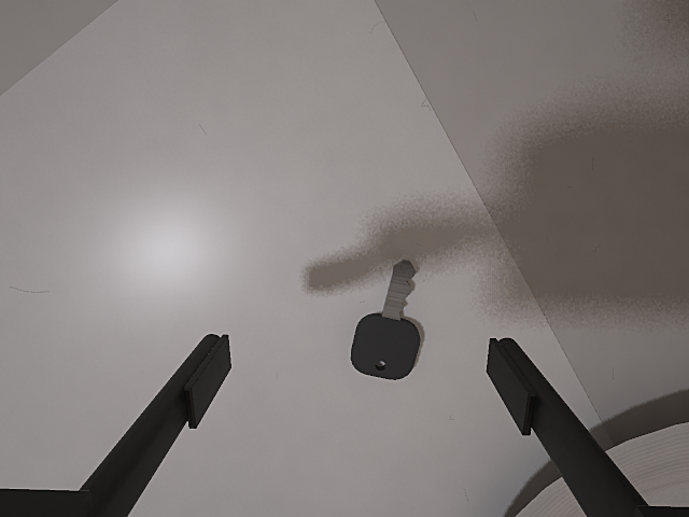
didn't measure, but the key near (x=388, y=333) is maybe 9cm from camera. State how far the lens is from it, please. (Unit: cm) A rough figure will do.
14cm
